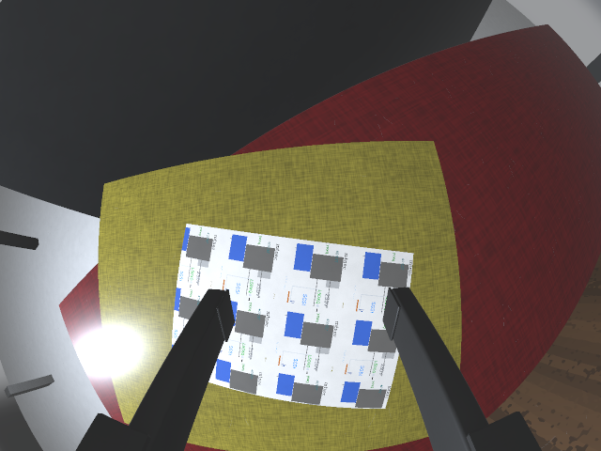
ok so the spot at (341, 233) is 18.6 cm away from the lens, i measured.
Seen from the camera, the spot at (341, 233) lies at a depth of 18.6 cm.
